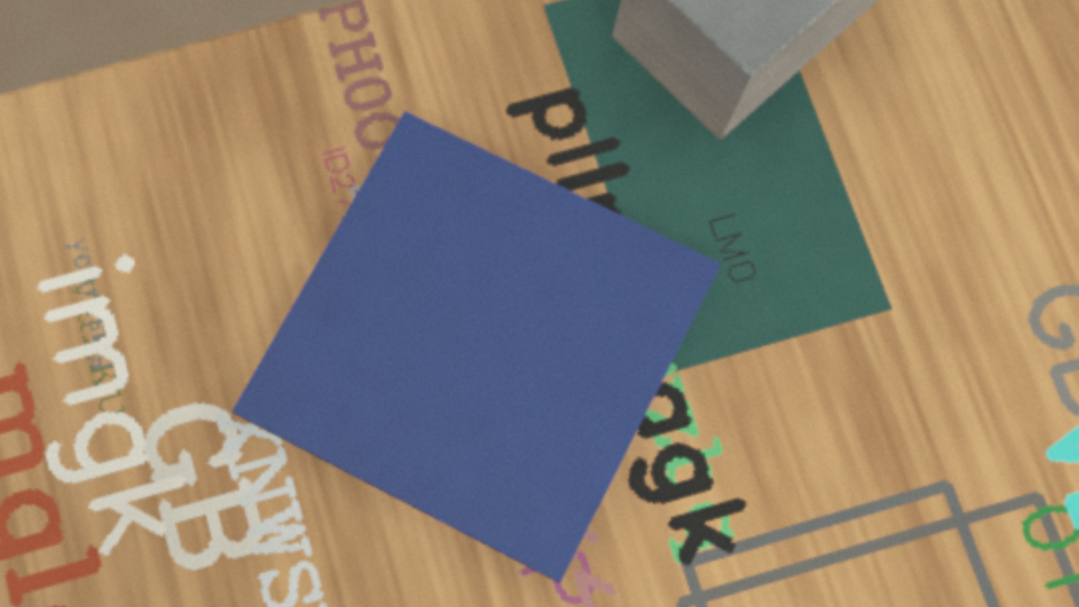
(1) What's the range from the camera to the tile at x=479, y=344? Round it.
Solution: 0.27 m.
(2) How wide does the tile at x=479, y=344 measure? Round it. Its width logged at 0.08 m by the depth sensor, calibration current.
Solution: 0.08 m.
